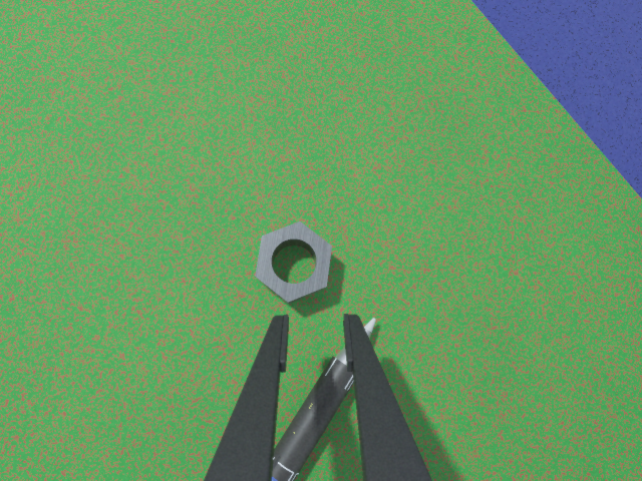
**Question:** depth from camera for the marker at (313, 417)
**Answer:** roughly 7.5 in

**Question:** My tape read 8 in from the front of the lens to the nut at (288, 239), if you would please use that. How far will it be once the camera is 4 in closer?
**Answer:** 4 in

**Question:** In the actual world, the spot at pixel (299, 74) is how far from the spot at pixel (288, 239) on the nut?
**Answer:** roughly 3.7 in

